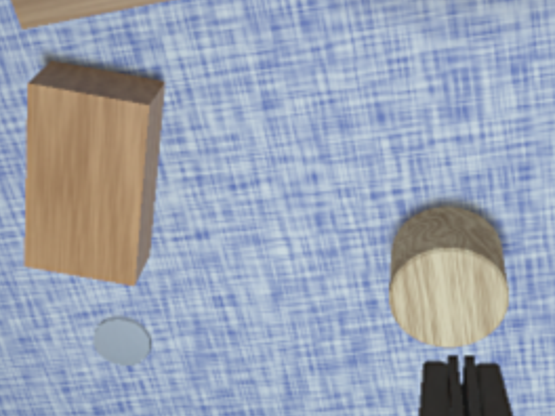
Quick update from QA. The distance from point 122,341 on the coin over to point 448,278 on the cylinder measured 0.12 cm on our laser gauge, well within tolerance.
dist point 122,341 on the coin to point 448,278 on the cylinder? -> About 0.125 m, going by the photo. Is 0.12 cm a typo?
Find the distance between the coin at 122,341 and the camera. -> 0.335 m.
